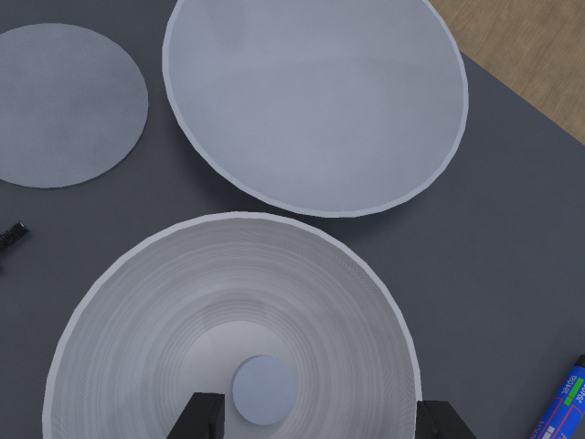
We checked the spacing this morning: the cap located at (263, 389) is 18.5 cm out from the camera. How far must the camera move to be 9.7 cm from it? 8.8 cm
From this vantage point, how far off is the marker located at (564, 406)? 21.8 cm
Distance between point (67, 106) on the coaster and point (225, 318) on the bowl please 13.1 cm
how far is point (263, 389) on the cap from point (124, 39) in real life 19.4 cm
